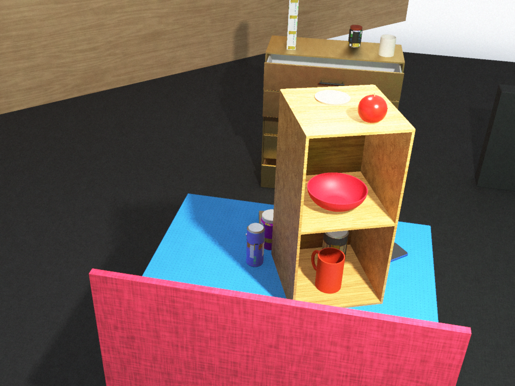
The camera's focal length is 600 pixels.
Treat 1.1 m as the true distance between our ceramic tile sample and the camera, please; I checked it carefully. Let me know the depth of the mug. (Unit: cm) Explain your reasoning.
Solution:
Real size ≈ 13.1 cm
Opposite edges: (328, 247), (328, 293)
Size in the image = 293 - 247 = 46 px
Depth = focal length × real size / size in the image = 600 × 13.1 / 46 = 170.9 cm
